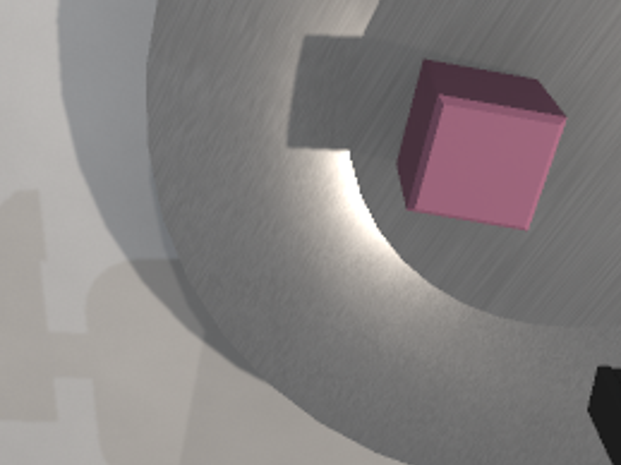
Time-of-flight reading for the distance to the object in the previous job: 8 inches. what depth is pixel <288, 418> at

9.2 inches.

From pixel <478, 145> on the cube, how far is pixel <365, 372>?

2.9 inches.

